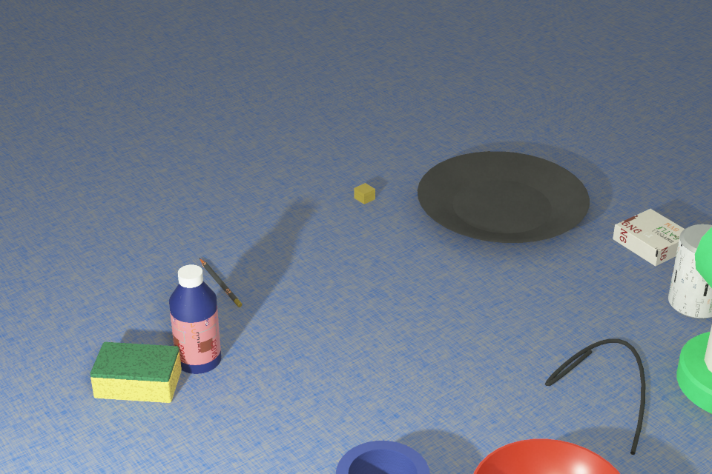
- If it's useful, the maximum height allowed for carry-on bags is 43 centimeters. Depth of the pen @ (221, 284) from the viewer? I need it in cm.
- approximately 165 centimeters
